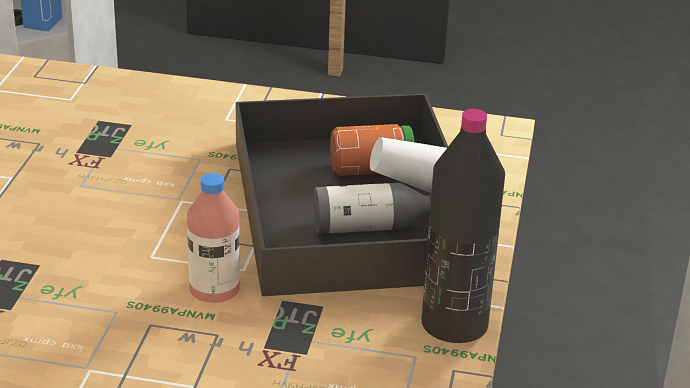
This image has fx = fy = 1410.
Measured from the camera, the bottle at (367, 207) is 2 meters away.
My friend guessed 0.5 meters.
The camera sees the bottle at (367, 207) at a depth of 2 meters.
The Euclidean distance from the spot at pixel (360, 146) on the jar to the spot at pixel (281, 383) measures 0.5 meters.
